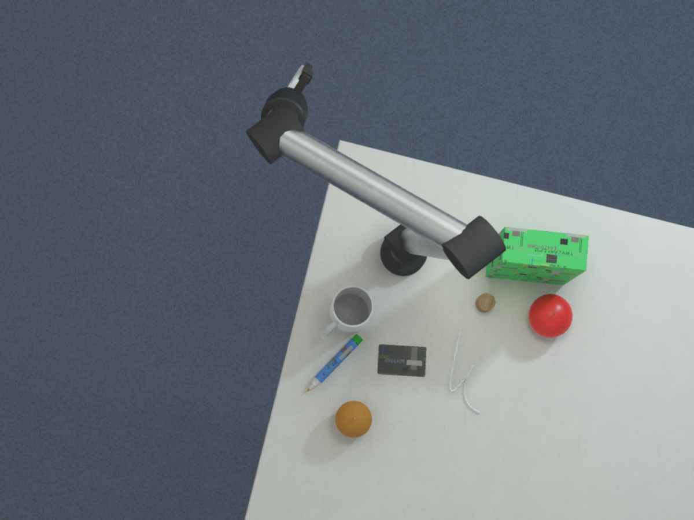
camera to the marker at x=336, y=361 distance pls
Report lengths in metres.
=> 2.89 meters
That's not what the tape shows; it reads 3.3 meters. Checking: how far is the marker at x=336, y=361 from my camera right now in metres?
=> 3.3 meters
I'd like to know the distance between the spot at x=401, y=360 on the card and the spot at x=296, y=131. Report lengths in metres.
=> 0.71 meters
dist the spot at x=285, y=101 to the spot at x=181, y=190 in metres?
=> 1.54 meters
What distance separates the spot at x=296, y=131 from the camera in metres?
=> 2.8 meters
